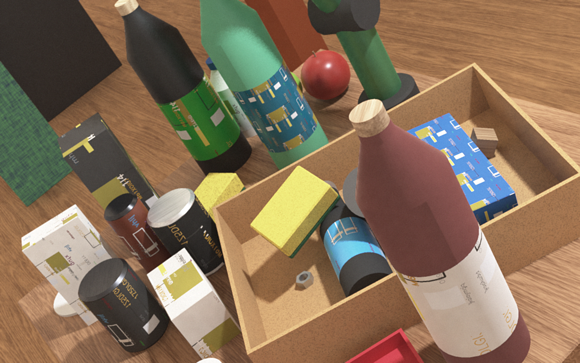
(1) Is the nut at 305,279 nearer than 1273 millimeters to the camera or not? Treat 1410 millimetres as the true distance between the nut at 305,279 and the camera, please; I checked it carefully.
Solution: no
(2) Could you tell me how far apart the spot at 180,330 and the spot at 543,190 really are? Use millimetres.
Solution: 603 millimeters
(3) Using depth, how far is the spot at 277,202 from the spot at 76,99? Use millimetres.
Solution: 4363 millimeters
